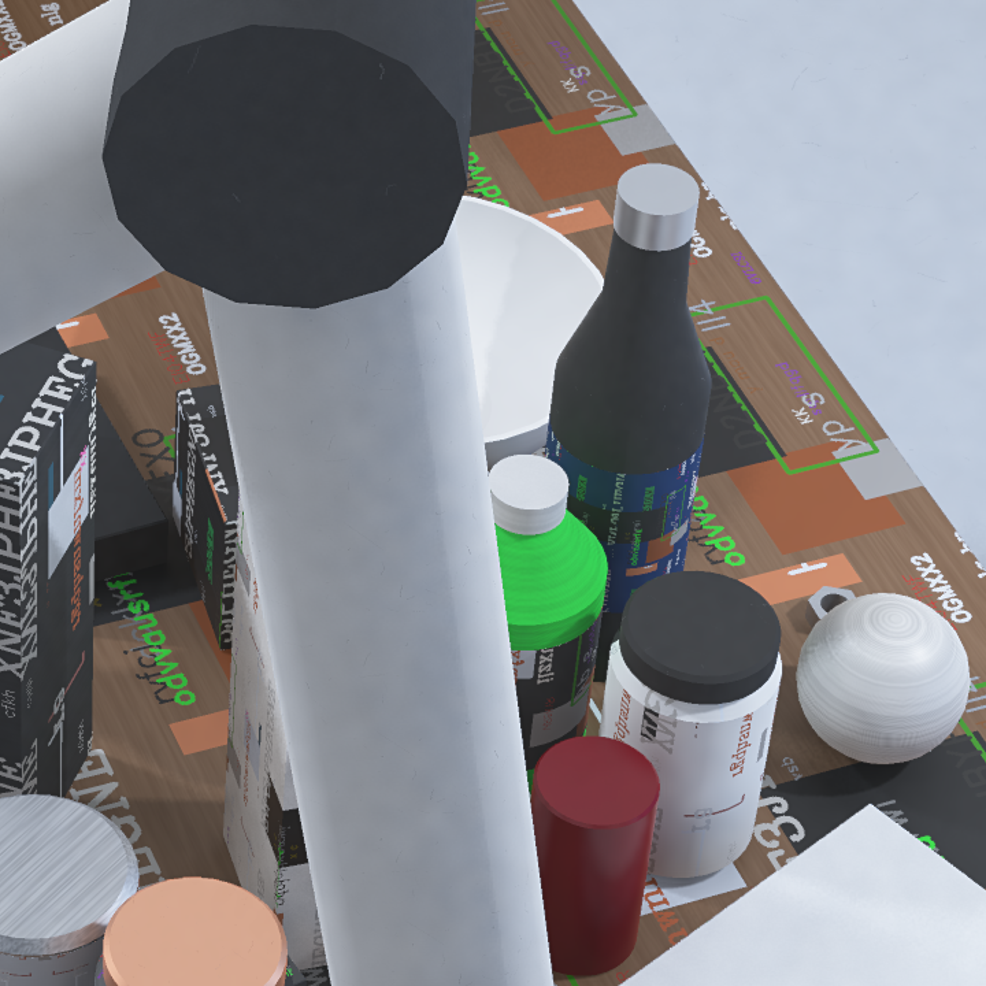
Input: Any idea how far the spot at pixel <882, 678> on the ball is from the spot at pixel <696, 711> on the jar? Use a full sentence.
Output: The straight-line distance between the spot at pixel <882, 678> on the ball and the spot at pixel <696, 711> on the jar is 0.3 feet.
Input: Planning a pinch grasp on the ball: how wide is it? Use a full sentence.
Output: The ball has a width of 0.2 feet.
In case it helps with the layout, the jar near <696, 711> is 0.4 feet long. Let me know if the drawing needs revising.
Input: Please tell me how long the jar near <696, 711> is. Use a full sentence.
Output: Along its longest axis, the jar near <696, 711> measures 0.4 feet.
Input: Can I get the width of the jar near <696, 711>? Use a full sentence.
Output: The jar near <696, 711> has a width of 0.2 feet.
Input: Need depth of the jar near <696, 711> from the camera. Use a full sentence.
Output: The distance from the camera to the jar near <696, 711> is 4.9 feet.
